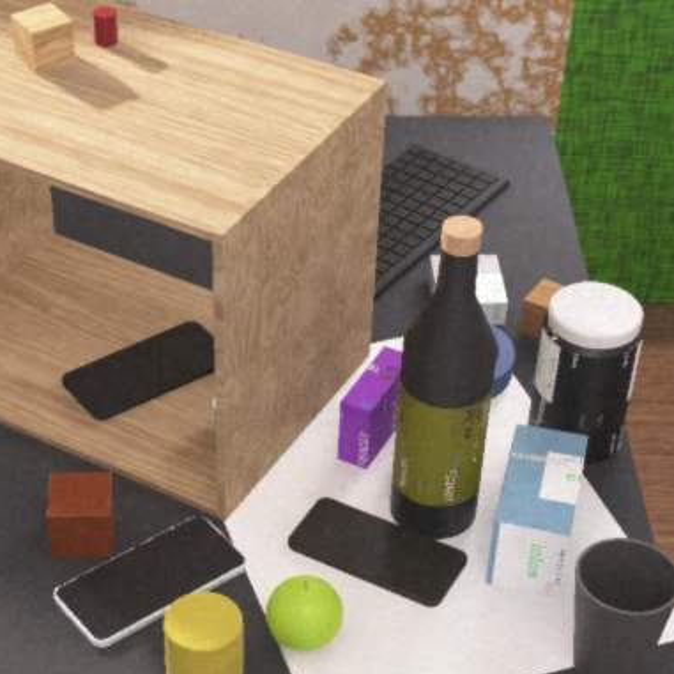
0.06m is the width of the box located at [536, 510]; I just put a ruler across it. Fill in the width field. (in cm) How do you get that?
True span = 6.0 cm, as given
Answer: 6.0 cm
